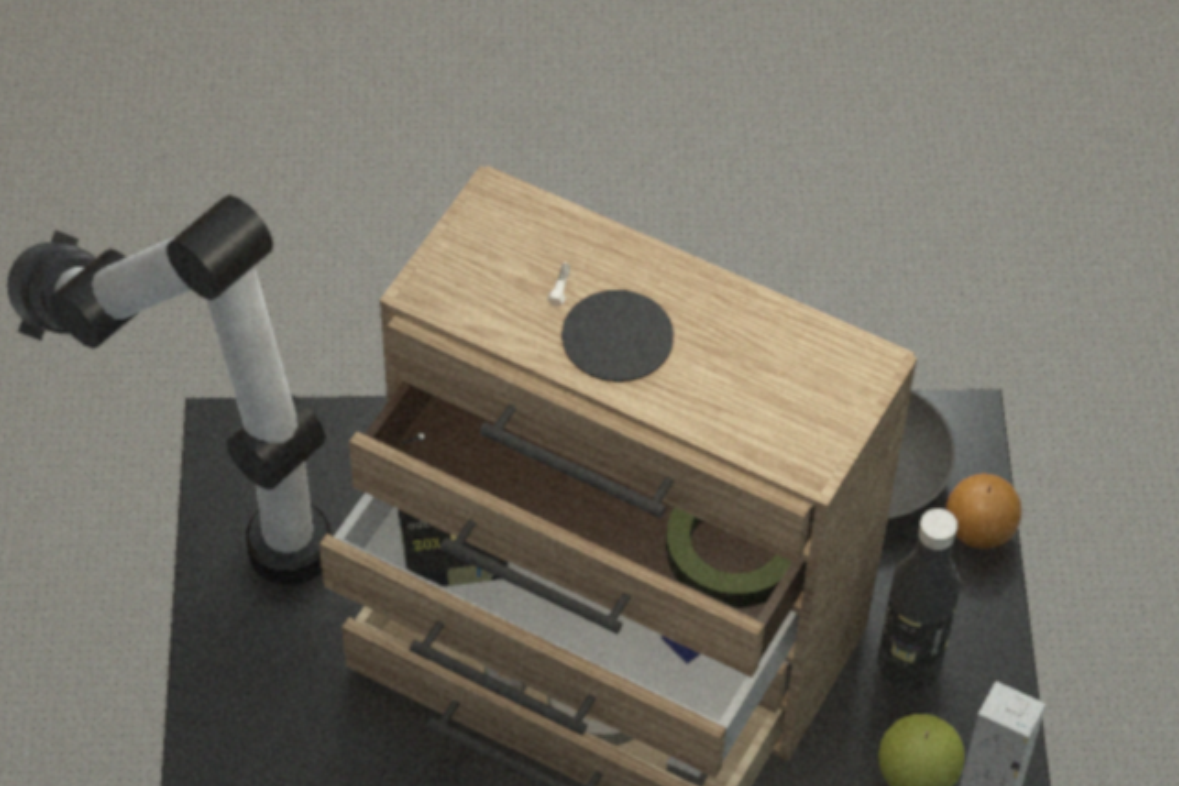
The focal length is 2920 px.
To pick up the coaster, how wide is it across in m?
0.09 metres
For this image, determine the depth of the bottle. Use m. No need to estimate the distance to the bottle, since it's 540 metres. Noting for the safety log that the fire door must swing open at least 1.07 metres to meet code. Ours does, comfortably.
That 540 metres doesn't fit this picture. I'd estimate 2.55 metres.
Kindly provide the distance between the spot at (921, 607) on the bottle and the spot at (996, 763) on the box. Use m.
0.16 metres
